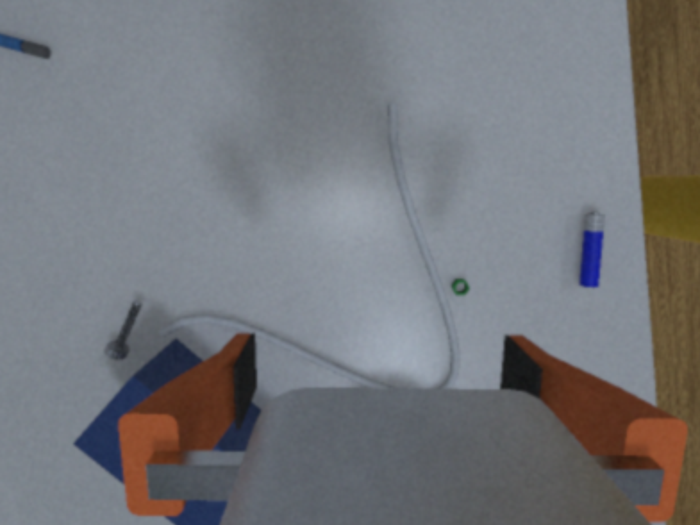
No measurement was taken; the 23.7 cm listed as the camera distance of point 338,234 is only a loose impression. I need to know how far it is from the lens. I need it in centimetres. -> 26.9 cm
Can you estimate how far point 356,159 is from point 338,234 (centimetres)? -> 4.7 cm
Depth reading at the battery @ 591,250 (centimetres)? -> 25.9 cm
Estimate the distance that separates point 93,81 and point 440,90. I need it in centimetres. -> 20.8 cm
